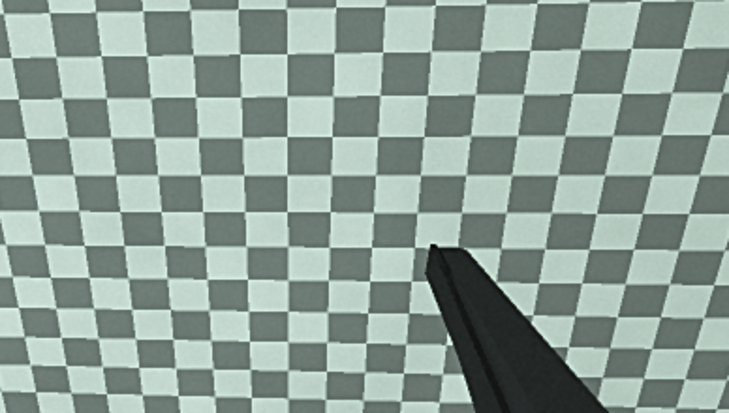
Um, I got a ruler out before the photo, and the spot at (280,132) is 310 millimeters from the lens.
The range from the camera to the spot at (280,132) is 310 millimeters.
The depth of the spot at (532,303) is 367 millimeters.
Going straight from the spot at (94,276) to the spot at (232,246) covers 65 millimeters.
